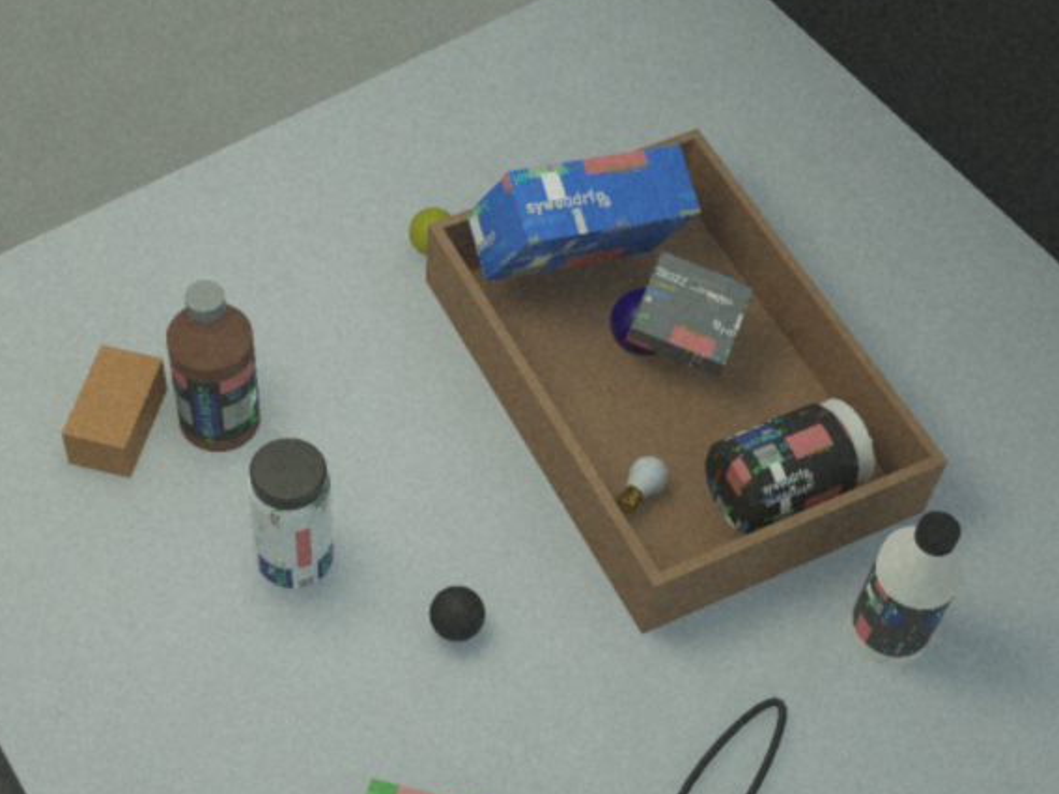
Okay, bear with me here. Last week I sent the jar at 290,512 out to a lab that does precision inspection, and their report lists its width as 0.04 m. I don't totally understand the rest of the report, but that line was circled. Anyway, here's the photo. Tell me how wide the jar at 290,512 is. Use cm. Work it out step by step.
Physical span ≈ 4.0 cm (as stated)
No estimate is needed, so the answer is 4.0 cm.
